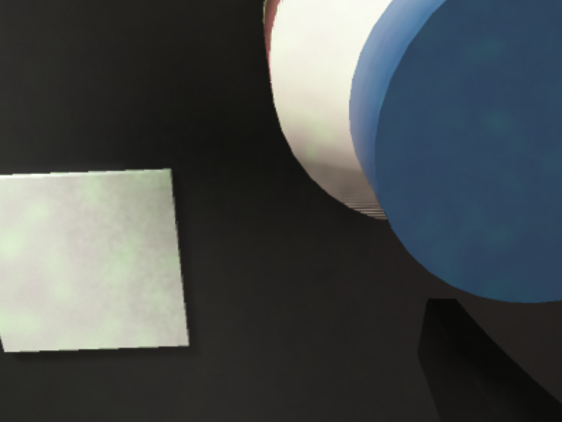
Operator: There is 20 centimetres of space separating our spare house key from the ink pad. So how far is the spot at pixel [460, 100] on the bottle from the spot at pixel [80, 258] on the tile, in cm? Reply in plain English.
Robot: Approximately 13.5 cm.
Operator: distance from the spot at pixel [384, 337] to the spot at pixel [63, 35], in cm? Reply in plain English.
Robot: About 12.5 cm, straight-line.
